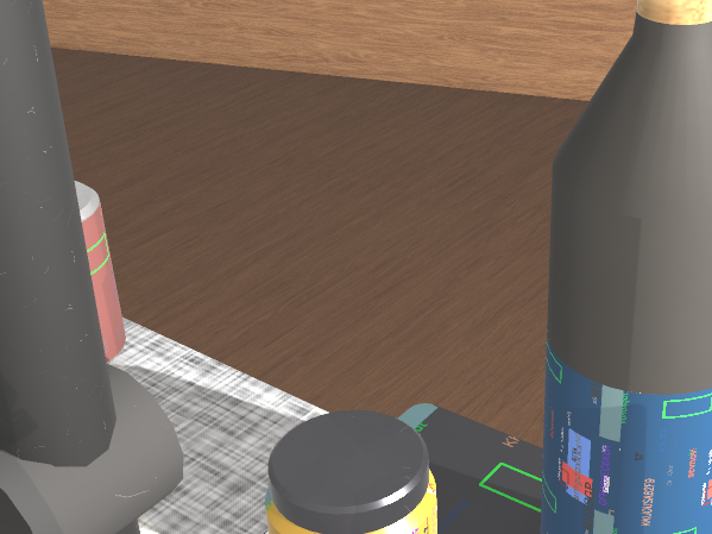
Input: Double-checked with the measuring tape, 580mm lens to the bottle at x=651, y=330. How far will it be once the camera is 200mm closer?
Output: 380mm
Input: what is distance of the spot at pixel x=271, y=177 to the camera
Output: Approx. 3437mm
